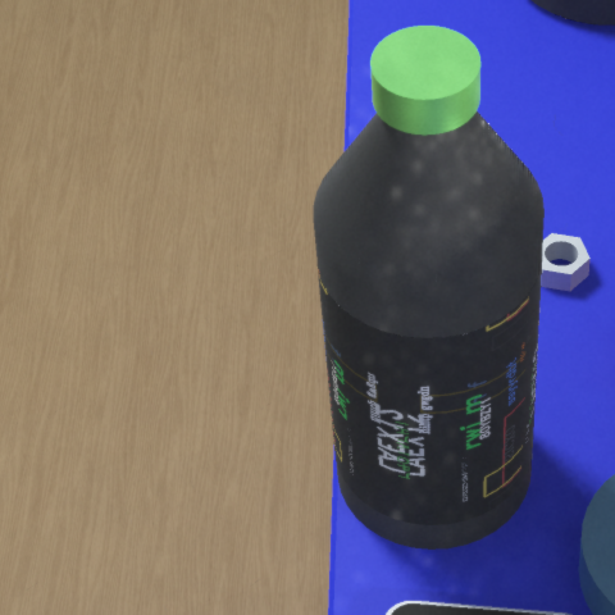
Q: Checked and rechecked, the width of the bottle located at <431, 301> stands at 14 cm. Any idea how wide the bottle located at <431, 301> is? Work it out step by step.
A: Physical span = 14.0 cm (as stated)
So the width is 14.0 cm.
